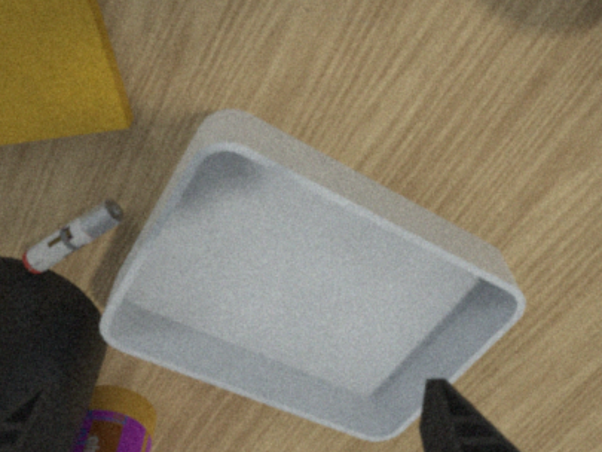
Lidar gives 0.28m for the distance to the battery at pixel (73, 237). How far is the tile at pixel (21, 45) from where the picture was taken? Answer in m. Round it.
0.23m
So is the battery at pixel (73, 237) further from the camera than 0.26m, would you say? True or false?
true
